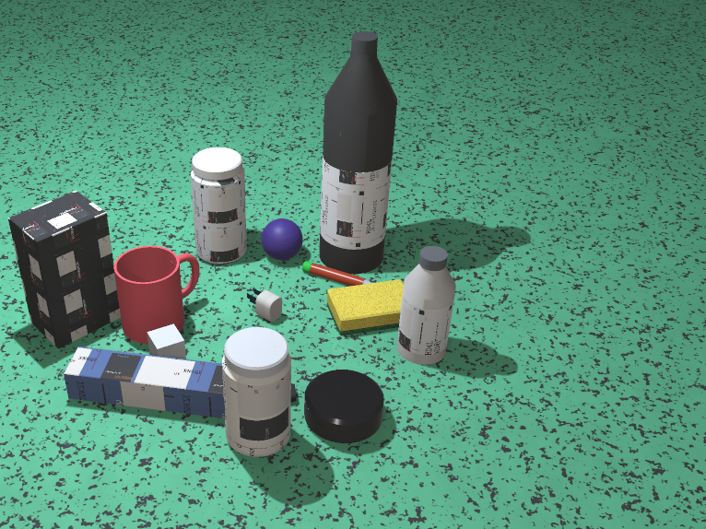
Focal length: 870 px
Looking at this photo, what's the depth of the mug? about 1011 millimeters
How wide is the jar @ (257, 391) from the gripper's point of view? about 67 millimeters
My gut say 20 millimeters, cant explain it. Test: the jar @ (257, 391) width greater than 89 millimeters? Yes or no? no
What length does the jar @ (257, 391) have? about 136 millimeters
